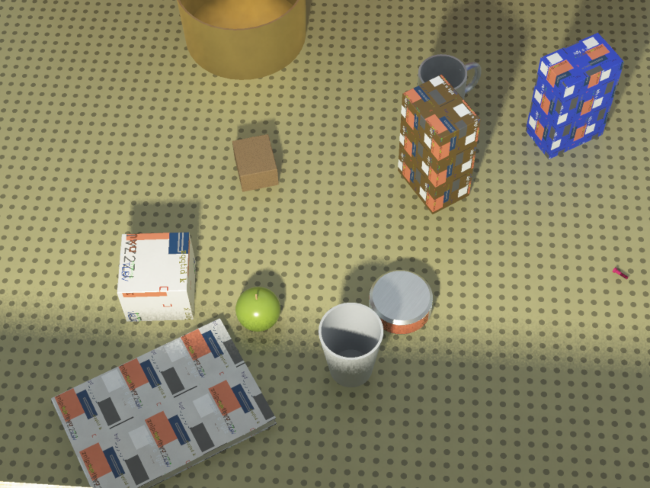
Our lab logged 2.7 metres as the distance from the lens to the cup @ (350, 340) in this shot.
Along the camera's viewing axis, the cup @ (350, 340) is 2.7 metres out.
